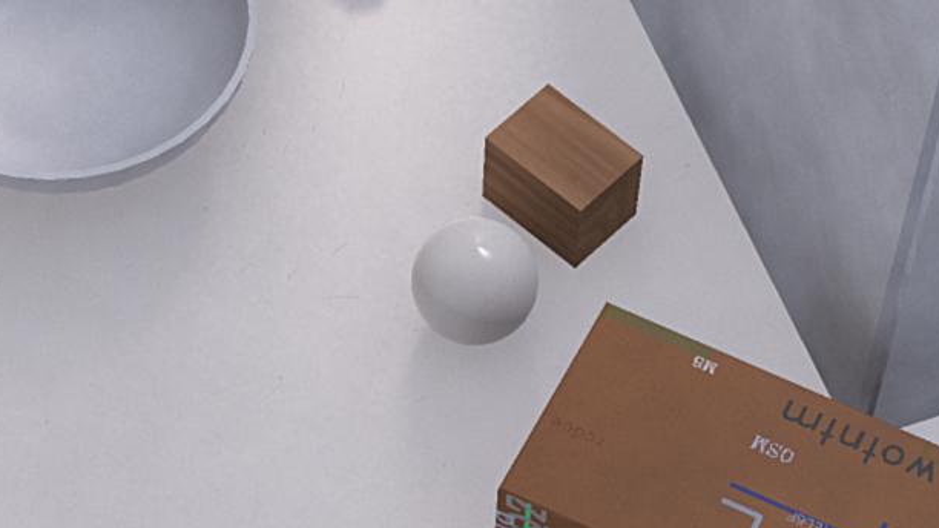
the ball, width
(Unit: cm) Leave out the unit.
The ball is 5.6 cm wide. 5.6
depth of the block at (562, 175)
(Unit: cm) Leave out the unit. 142.4
